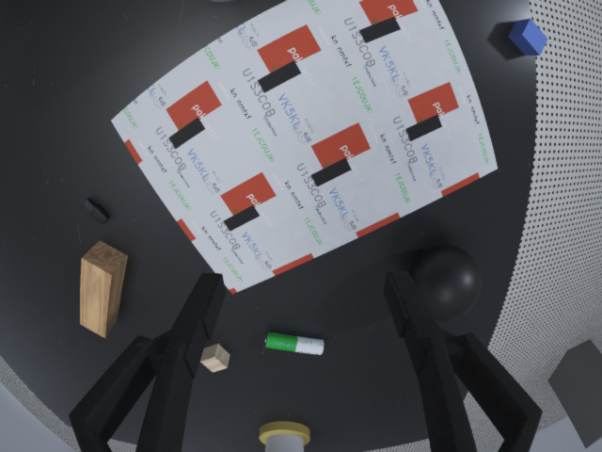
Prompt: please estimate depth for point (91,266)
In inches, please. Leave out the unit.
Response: 9.6

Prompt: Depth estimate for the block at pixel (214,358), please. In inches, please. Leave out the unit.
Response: 12.4

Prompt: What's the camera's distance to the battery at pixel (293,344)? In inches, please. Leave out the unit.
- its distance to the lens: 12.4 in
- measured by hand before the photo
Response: 12.4

